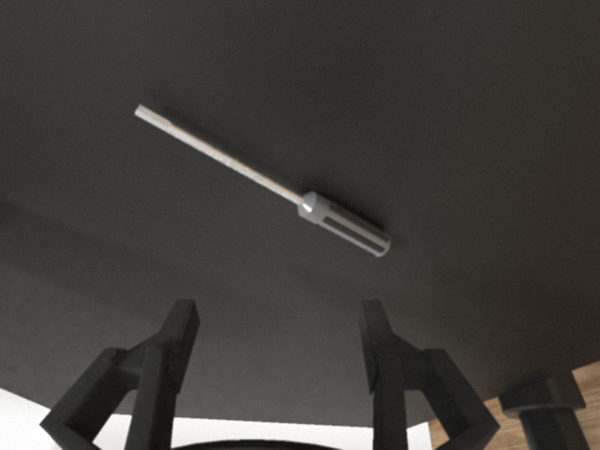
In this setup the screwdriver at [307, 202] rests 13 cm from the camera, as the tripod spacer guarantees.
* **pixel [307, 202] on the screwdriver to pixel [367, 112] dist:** 4 cm.
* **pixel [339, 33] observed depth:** 9 cm.
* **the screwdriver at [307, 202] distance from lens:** 13 cm.
